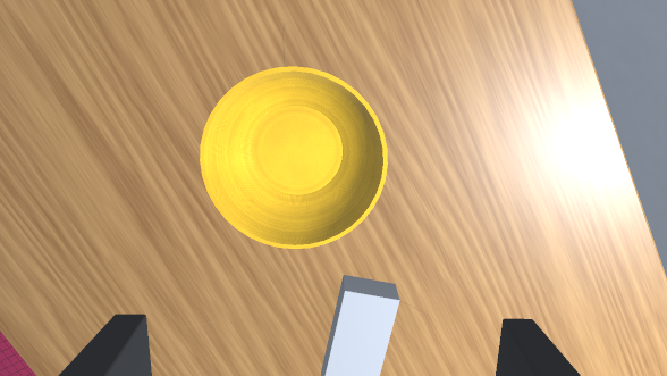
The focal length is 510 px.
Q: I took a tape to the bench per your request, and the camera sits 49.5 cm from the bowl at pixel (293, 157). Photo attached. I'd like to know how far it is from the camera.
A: 49.5 cm
